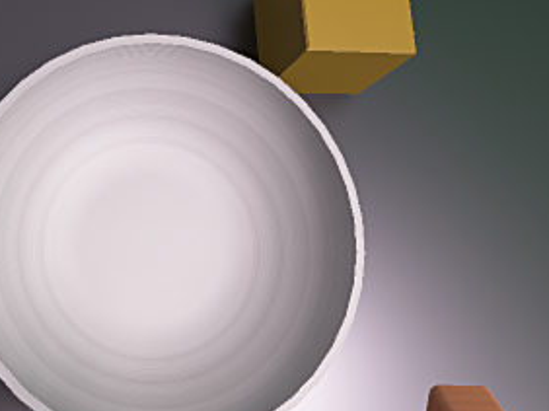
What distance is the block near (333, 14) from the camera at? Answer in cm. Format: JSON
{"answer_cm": 23.8}
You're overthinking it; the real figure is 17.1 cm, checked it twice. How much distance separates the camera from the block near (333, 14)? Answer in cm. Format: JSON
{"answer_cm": 17.1}
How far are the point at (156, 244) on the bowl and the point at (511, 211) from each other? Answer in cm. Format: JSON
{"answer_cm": 11.8}
